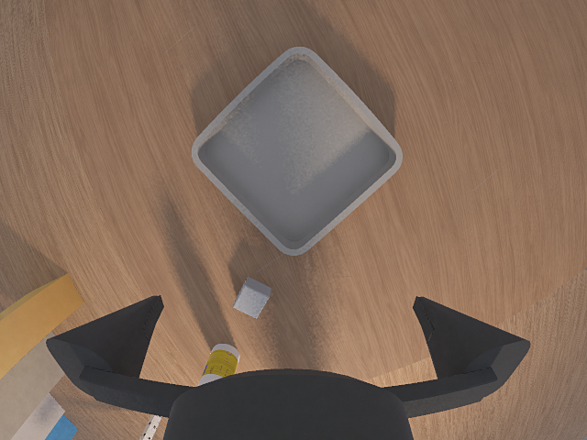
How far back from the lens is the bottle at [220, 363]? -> 36.4cm.
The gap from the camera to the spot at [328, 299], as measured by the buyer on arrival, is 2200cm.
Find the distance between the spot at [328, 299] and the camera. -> That 2200cm doesn't fit this picture. I'd estimate 38cm.
